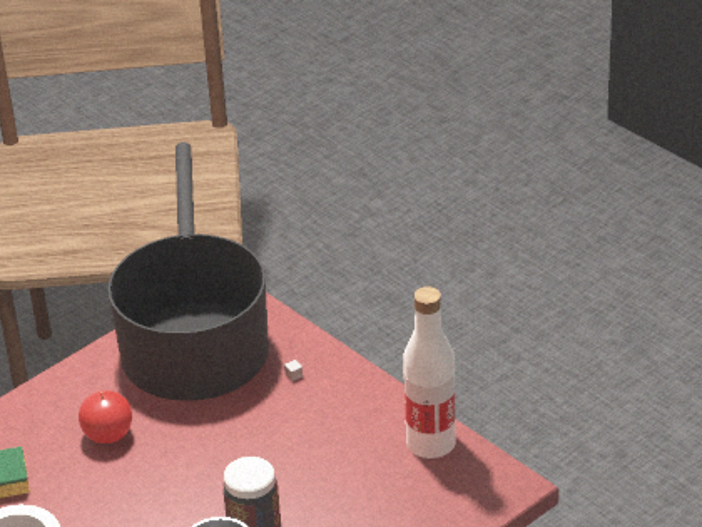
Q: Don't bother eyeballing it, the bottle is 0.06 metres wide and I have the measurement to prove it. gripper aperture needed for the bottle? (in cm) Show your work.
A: Actual size = 6.0 cm (given)
No estimate is needed, so the answer is 6.0 cm.
